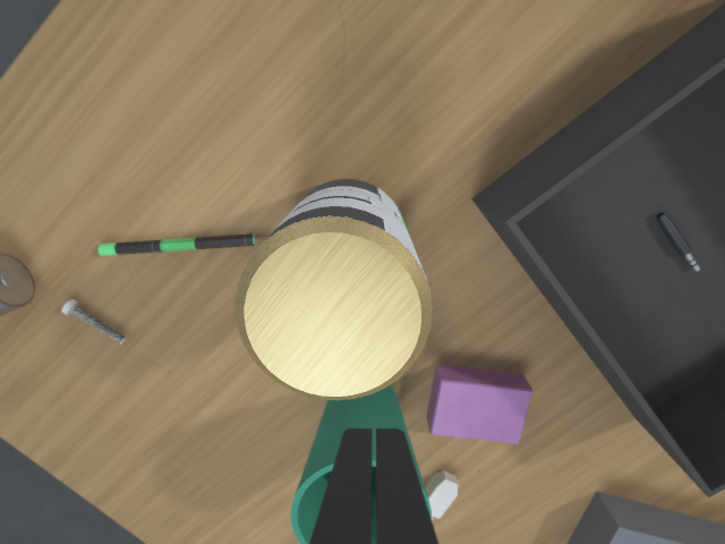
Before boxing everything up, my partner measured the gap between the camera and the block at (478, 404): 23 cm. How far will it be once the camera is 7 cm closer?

16 cm

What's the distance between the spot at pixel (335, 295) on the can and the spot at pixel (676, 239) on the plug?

roughly 18 cm

